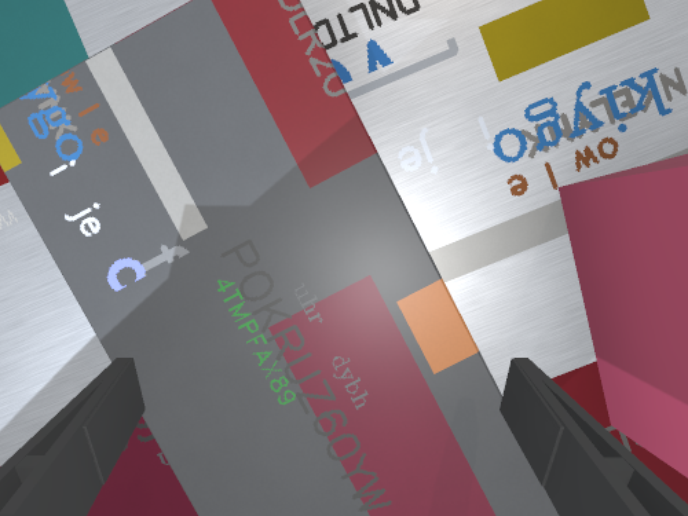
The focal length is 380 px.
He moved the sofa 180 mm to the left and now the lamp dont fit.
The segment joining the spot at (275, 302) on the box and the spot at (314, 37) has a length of 71 mm.
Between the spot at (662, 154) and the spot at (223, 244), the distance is 173 mm.
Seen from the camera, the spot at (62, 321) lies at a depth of 152 mm.
